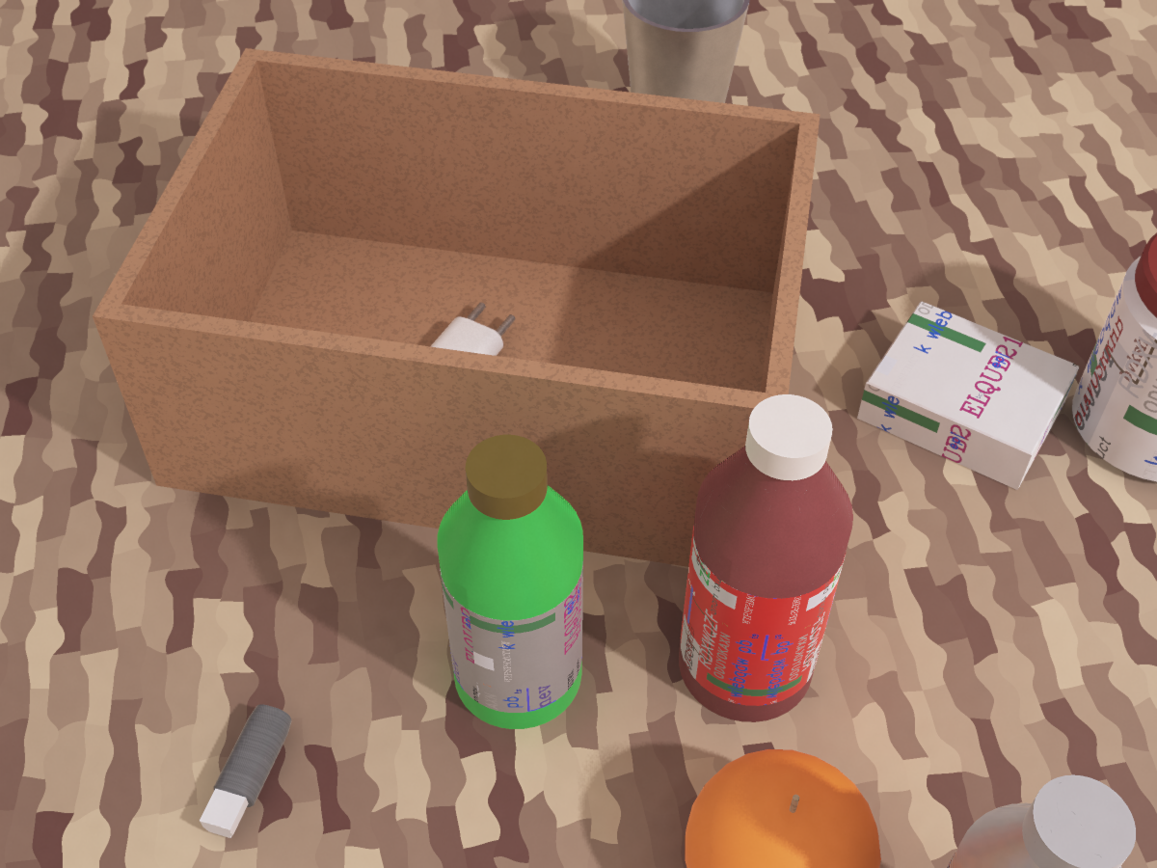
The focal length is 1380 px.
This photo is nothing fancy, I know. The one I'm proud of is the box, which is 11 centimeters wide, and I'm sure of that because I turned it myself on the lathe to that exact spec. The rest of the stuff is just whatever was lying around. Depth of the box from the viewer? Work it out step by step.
Real size = 11.0 cm (your figure)
Edges: (885, 355), (1050, 428)
Size in pixels = sqrt((1050 - 885)^2 + (428 - 355)^2) = 180 px
Distance = focal length * real size / size in pixels = 1380 * 11.0 / 180 = 84.3 cm
